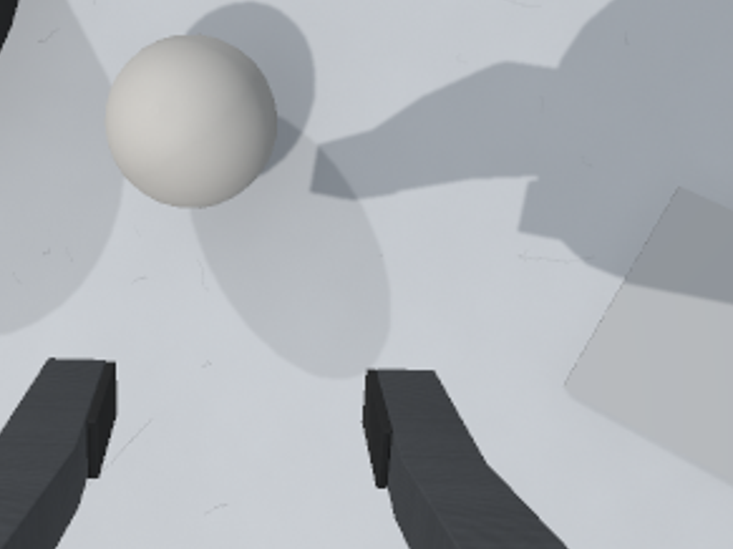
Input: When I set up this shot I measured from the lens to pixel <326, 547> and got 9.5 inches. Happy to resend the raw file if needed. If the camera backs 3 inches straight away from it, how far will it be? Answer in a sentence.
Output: That would be 12.5 inches.
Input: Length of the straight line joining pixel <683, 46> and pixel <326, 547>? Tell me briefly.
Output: Straight line: 5.9 inches.
